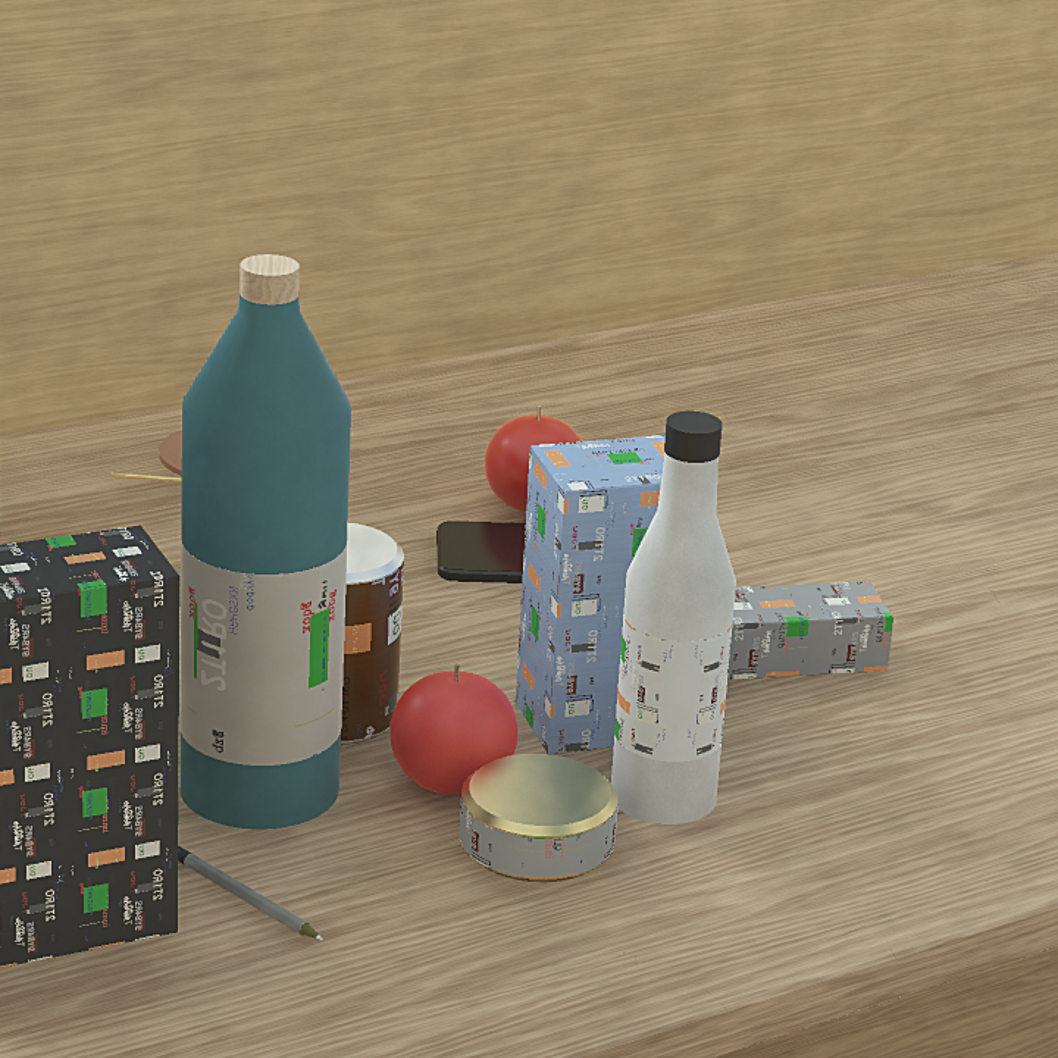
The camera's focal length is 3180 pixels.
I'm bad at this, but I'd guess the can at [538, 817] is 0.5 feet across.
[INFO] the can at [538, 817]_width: 0.3 feet
